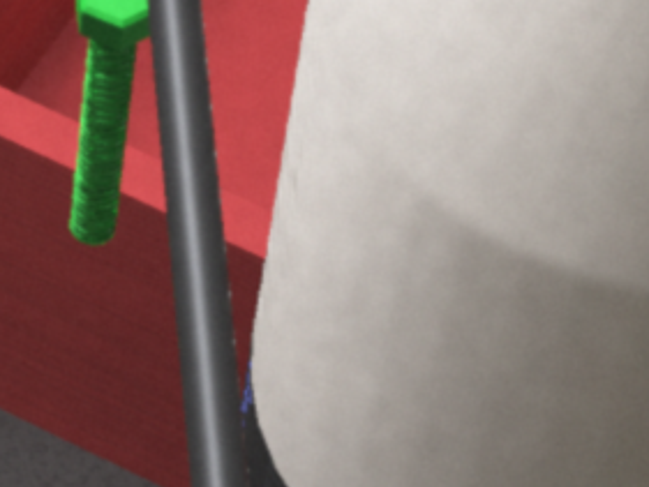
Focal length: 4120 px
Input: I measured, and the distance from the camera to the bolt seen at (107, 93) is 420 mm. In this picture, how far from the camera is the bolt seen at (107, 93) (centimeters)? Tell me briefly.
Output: 42cm.
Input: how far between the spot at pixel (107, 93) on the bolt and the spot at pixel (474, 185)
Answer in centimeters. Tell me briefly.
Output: Straight line: 7.7cm.
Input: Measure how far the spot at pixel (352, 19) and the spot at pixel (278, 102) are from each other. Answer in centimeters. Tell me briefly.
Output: Straight line: 30.2cm.
